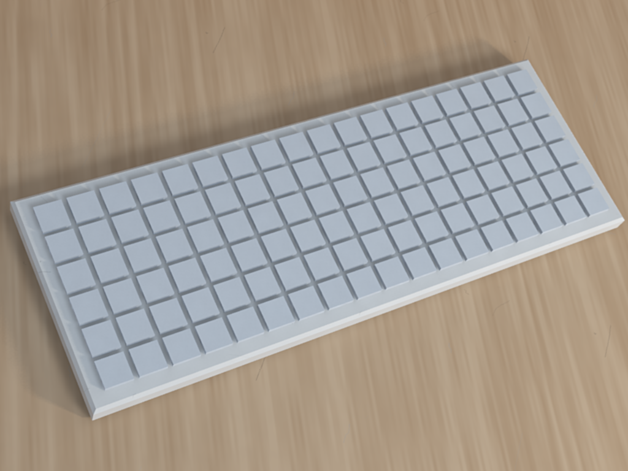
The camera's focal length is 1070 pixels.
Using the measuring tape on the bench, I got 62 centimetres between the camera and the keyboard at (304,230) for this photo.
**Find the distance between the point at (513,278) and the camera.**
Seen from the camera, the point at (513,278) lies at a depth of 66 centimetres.

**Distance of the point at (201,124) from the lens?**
The camera depth at the point at (201,124) is 66 centimetres.

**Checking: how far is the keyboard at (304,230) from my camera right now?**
Measured from the camera, the keyboard at (304,230) is 62 centimetres away.

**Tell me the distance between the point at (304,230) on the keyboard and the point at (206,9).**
Measured in 3D, the distance from the point at (304,230) on the keyboard to the point at (206,9) is 17 centimetres.

